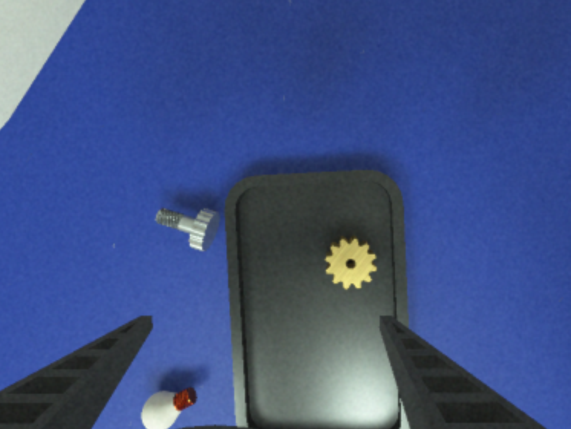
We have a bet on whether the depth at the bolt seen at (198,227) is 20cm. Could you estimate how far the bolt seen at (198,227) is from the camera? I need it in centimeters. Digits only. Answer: 23
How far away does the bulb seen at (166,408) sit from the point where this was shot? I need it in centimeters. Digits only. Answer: 26
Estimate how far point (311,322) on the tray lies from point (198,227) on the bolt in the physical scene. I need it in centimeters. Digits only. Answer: 10
